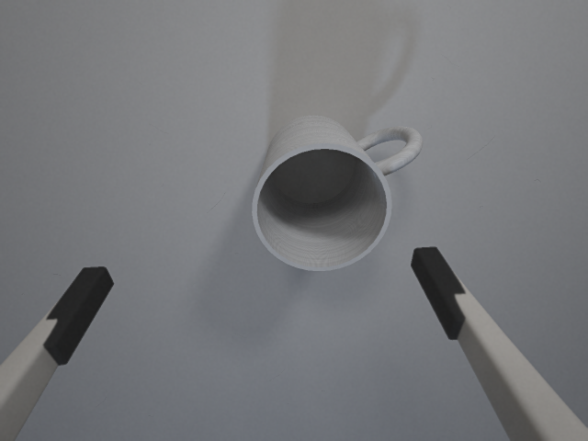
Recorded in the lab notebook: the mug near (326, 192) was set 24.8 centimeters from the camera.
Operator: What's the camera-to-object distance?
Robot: 24.8 centimeters
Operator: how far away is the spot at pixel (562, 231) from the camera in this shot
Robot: about 26.7 centimeters
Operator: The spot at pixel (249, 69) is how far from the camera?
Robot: about 21.3 centimeters
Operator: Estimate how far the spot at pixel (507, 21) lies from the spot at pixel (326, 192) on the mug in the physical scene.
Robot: about 15.9 centimeters
